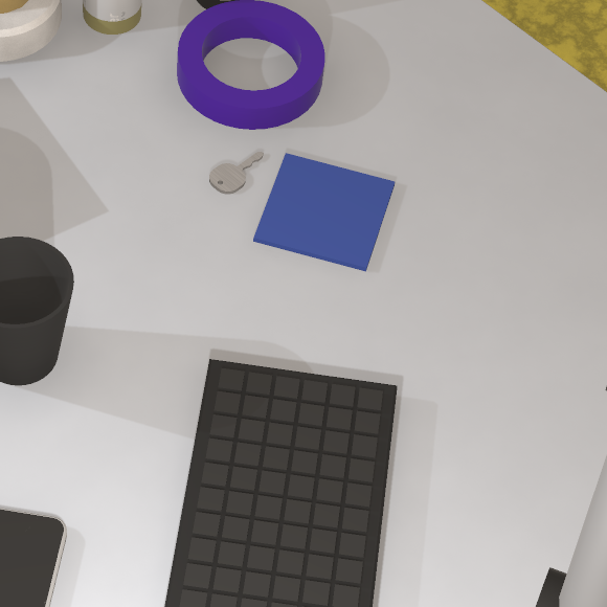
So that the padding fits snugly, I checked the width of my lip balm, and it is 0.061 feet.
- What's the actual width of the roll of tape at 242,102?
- 0.4 feet or so.
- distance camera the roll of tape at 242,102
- The roll of tape at 242,102 sits about 5.4 feet away.
